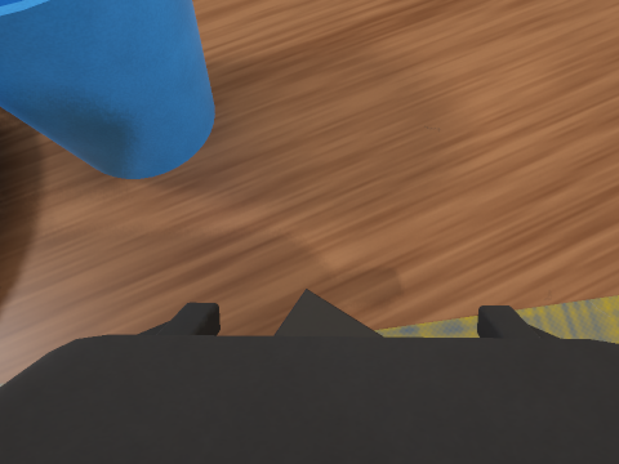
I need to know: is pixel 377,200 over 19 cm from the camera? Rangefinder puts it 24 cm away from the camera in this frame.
yes

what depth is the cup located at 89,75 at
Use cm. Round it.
17 cm

